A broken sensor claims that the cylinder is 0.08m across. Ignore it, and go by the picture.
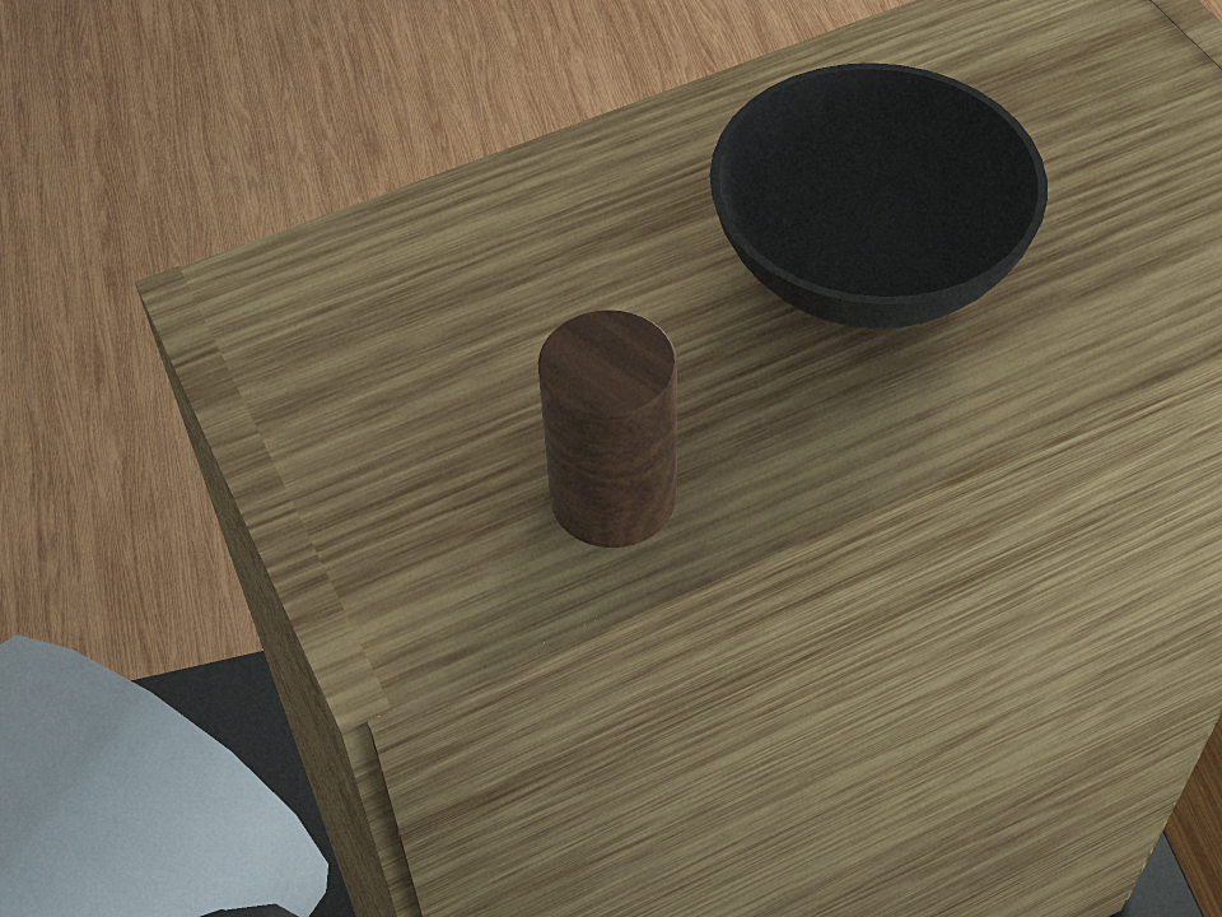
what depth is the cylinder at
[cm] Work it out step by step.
Actual span ≈ 3.7 cm
Edges: (544, 428), (676, 428)
Span in pixels = 676 - 544 = 132 px
Focal length ≈ 1850 px
Depth = focal length × actual span / span in pixels = 1850 × 3.7 / 132 = 51.9 cm
